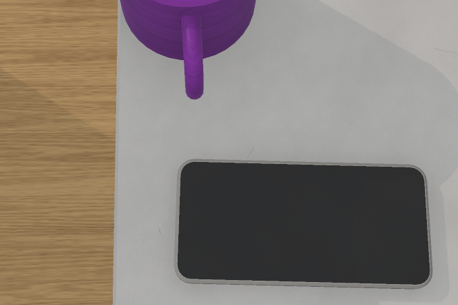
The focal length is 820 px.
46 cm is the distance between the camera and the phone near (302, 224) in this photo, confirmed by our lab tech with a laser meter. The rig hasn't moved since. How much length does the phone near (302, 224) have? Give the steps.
Depth = 46.0 cm (your figure)
Edges: (175, 220), (430, 227)
Size in the image = sqrt((430 - 175)^2 + (227 - 220)^2) = 255 px
Actual size = depth * size in the image / focal length = 46.0 * 255 / 820 = 14.3 cm
